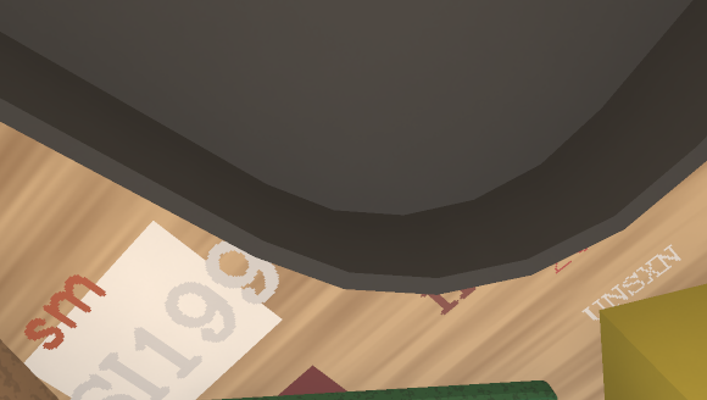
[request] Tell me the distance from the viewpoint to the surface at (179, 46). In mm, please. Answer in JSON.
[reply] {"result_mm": 97}
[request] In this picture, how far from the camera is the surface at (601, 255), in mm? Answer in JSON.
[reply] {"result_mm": 129}
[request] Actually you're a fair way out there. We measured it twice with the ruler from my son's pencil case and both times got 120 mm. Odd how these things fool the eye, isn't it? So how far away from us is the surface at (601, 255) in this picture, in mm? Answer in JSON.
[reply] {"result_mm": 120}
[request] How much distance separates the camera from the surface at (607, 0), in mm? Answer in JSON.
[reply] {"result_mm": 97}
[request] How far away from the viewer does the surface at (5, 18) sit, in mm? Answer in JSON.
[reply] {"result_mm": 84}
